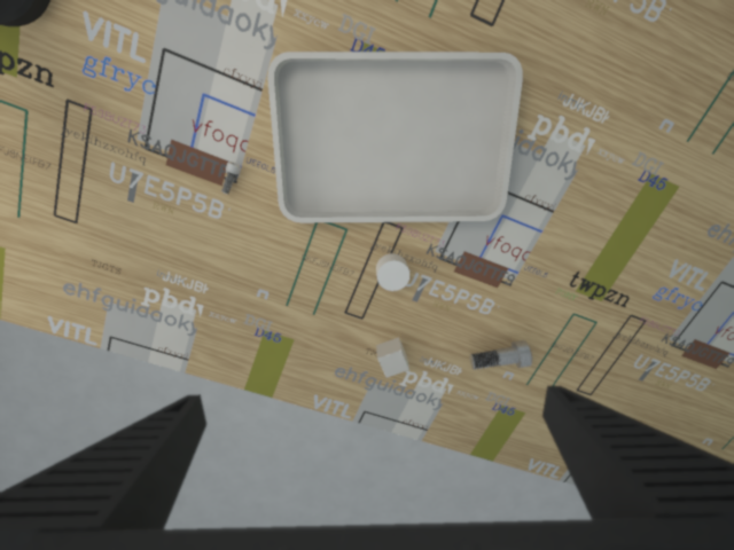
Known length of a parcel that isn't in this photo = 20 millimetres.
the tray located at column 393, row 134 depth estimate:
387 millimetres
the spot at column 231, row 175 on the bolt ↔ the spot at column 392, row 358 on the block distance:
255 millimetres
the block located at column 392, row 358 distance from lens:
454 millimetres
